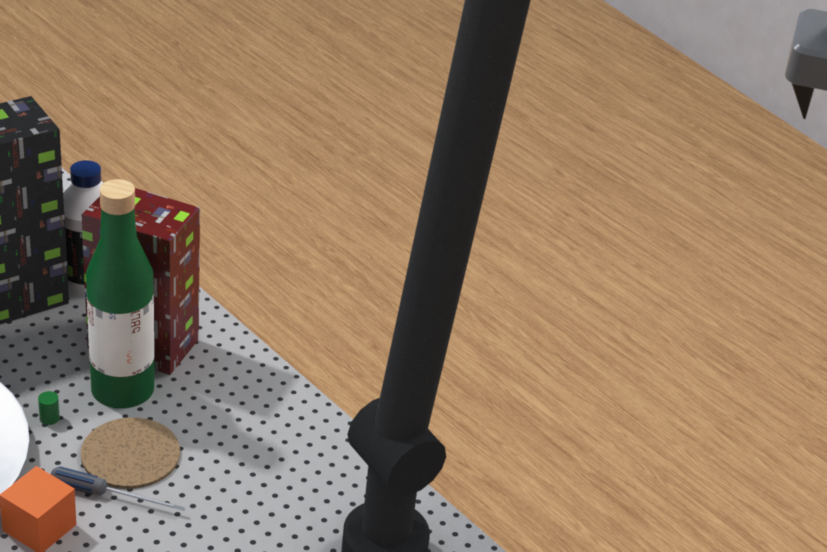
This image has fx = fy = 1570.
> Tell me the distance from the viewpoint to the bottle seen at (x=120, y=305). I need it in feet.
4.6
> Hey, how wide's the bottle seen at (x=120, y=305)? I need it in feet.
0.2
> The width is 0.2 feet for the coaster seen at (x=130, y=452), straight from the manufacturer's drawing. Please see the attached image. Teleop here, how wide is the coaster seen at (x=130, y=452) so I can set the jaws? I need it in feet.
0.2
